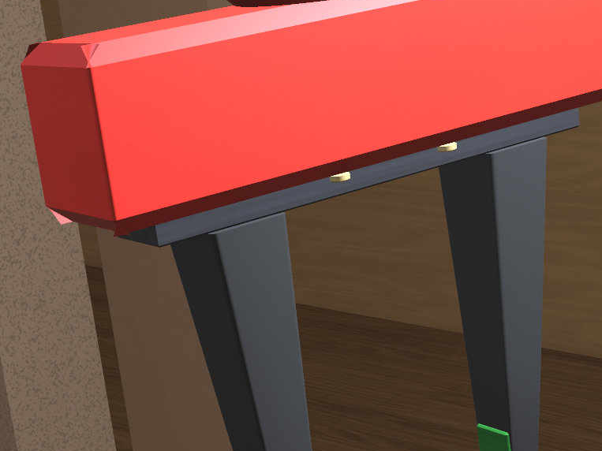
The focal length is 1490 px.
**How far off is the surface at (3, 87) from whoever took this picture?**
1.82 metres

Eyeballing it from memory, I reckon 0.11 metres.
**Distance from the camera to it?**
1.82 metres

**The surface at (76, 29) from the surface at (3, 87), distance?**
0.94 metres

